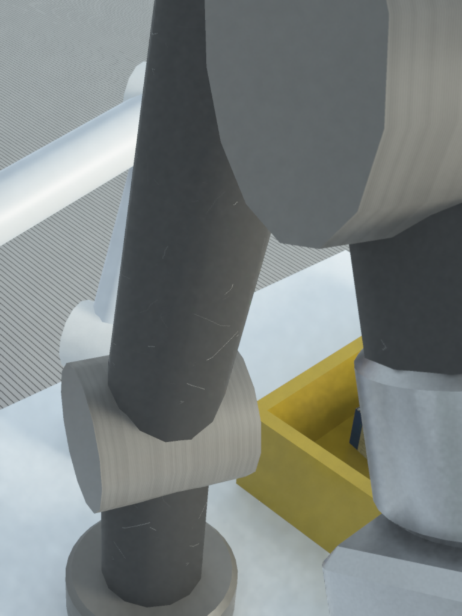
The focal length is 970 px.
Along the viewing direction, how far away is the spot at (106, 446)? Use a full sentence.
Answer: The depth of the spot at (106, 446) is 50.9 centimetres.
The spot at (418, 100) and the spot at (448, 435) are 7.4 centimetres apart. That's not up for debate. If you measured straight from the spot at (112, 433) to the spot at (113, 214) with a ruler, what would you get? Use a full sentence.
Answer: Measured in 3D, the distance from the spot at (112, 433) to the spot at (113, 214) is 203.6 centimetres.
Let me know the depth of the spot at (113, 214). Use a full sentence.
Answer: The range from the camera to the spot at (113, 214) is 251.2 centimetres.
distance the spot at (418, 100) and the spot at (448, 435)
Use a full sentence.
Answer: Between the spot at (418, 100) and the spot at (448, 435), the distance is 7.4 centimetres.
